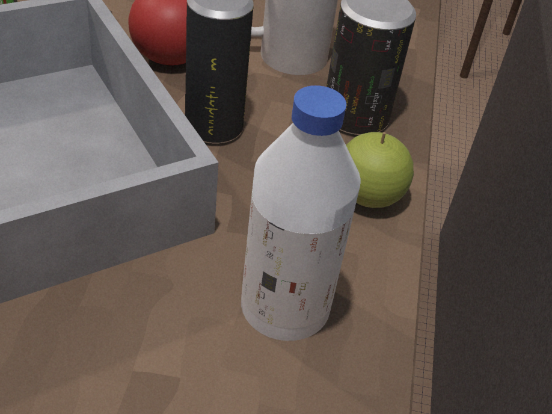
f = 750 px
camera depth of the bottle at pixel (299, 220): 44.3 cm
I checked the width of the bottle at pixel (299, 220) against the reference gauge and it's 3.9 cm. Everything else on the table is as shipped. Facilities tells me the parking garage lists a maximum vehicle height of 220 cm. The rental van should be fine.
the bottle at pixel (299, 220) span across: 3.9 cm
